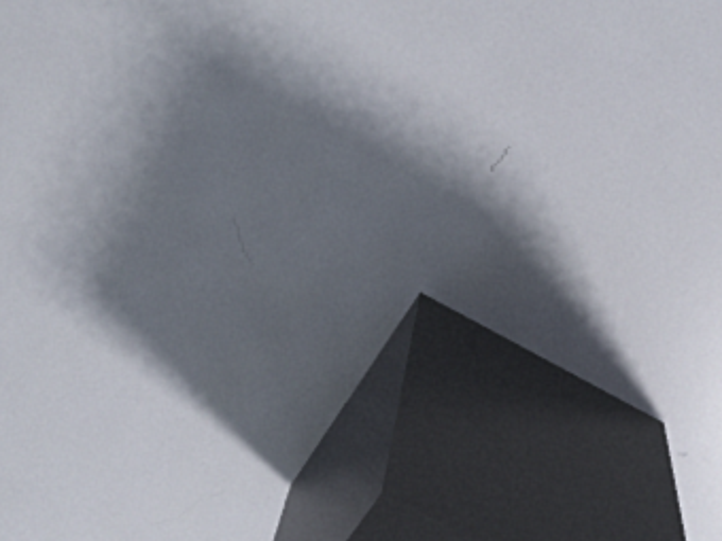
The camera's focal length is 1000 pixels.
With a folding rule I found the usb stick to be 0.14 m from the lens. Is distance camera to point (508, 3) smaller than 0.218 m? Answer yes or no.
yes
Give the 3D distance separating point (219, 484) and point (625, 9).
around 0.122 m
